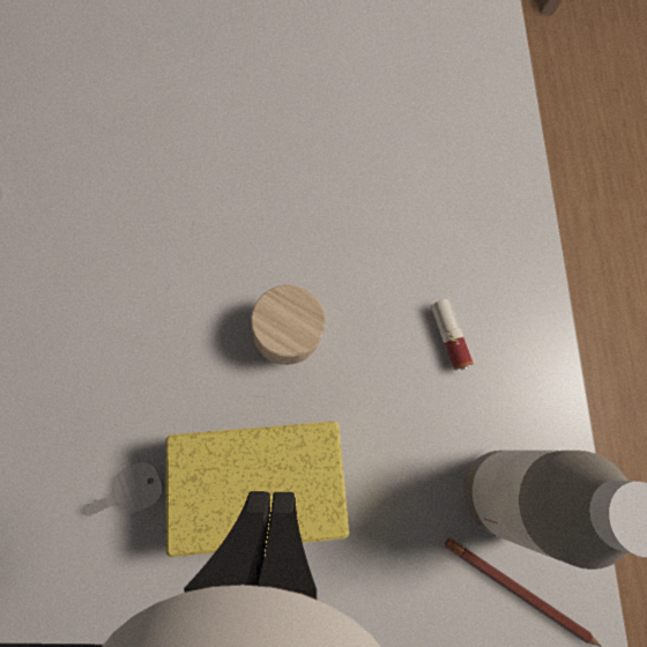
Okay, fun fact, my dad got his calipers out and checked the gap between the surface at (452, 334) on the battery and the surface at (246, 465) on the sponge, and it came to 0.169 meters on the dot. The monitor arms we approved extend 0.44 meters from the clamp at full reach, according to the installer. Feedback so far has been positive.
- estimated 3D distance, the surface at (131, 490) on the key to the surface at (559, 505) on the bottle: 0.251 meters
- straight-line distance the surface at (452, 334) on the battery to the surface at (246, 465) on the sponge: 0.169 meters
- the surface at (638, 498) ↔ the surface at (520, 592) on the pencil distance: 0.143 meters
